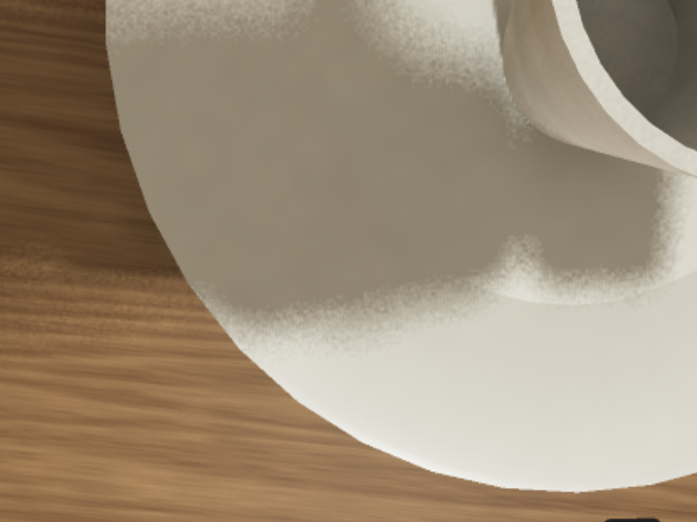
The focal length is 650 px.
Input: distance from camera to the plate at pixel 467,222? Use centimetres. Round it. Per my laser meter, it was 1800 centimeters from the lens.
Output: That 1800 centimeters doesn't fit this picture. I'd estimate 17 centimeters.
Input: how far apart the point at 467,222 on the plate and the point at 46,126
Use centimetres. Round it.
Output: approximately 11 centimeters
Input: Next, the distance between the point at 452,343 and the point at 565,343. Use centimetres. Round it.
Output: approximately 3 centimeters
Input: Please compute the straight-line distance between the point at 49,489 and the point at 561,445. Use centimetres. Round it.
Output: approximately 15 centimeters
